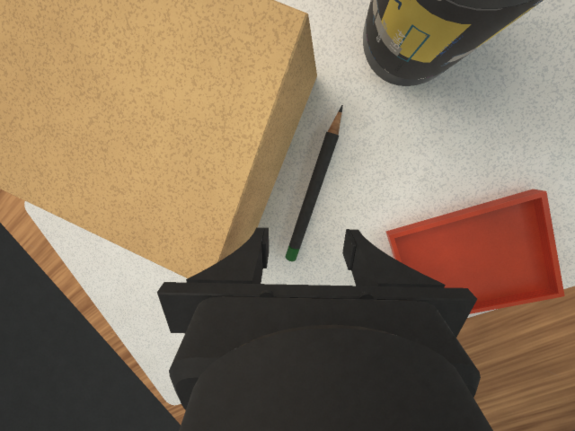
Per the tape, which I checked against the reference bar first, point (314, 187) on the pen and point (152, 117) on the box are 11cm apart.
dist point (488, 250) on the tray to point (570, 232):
5.3cm
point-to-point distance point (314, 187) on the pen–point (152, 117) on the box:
11cm
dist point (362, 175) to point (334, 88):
6.6cm
